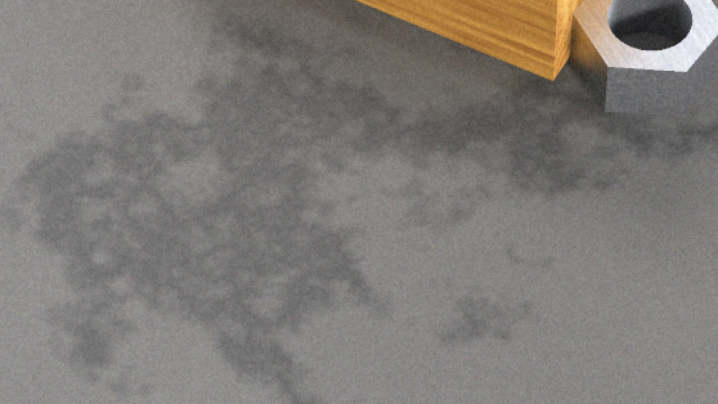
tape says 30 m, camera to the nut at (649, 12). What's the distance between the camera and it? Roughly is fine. About 30 inches, going by the photo. Is 30 m a typo?
